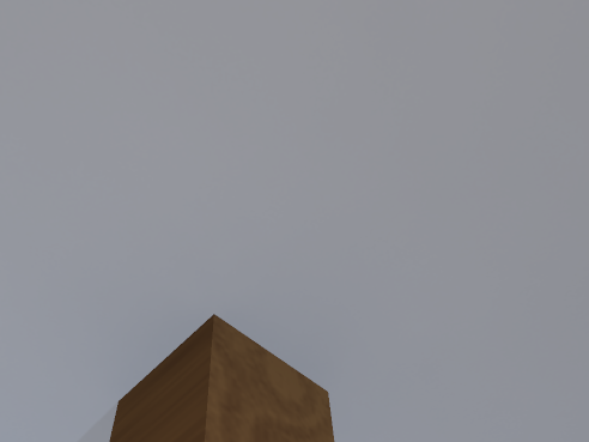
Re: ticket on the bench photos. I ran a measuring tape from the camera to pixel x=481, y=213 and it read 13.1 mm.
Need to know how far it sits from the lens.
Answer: 13.1 mm can't be right. It looks like about 13.1 centimeters.
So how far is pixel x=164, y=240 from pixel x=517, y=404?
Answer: 8.6 centimeters
